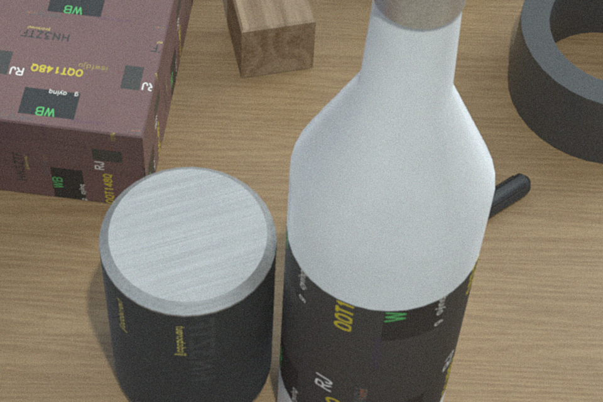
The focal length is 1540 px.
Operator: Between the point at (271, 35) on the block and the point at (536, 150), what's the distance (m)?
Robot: 0.151 m
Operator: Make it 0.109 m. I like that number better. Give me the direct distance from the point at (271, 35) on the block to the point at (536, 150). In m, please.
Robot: 0.151 m
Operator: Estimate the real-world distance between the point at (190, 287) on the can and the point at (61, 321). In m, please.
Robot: 0.136 m
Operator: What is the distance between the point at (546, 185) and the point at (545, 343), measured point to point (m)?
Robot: 0.094 m
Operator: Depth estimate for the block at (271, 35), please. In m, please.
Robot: 0.804 m
